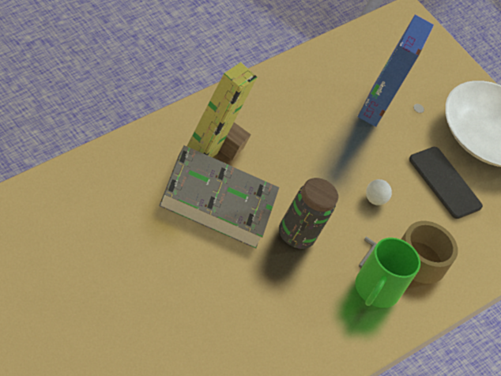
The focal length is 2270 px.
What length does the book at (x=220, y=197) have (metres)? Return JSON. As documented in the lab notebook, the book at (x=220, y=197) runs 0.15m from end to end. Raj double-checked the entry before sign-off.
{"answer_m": 0.15}
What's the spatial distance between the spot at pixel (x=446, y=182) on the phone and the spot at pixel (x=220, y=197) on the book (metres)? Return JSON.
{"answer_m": 0.39}
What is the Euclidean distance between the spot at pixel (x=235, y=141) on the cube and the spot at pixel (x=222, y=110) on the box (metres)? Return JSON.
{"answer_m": 0.1}
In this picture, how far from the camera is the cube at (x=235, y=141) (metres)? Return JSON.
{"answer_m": 3.25}
